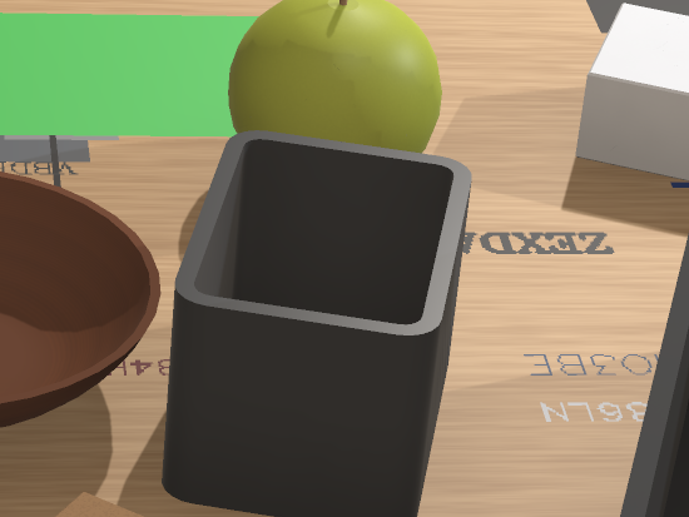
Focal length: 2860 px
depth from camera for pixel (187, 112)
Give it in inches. 39.1 inches.
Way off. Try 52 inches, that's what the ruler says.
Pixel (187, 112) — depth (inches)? 52 inches.
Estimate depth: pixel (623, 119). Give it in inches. 51.1 inches.
